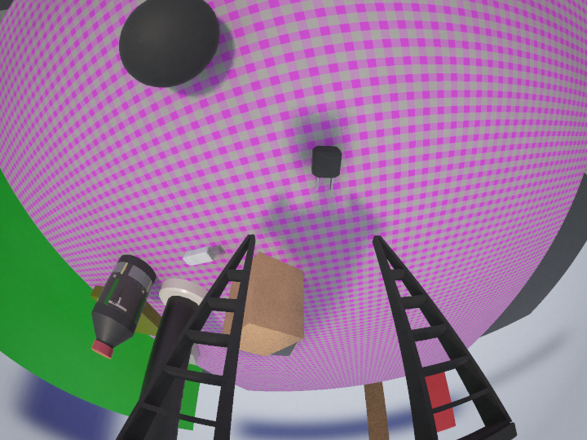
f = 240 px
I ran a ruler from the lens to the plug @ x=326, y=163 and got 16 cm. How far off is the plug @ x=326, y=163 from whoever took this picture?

16 cm.

